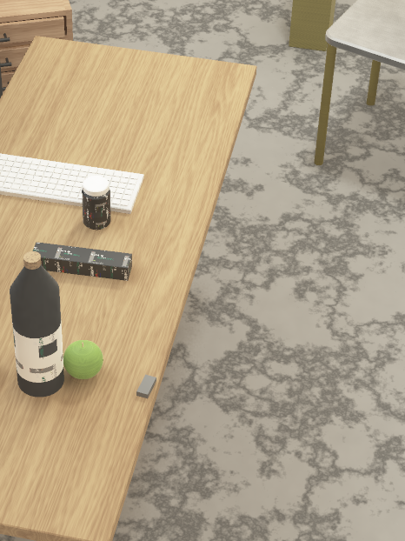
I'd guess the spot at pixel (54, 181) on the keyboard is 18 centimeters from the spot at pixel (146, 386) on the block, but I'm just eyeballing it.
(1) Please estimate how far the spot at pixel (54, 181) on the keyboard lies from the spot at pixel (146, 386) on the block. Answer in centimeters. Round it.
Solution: About 65 centimeters, straight-line.
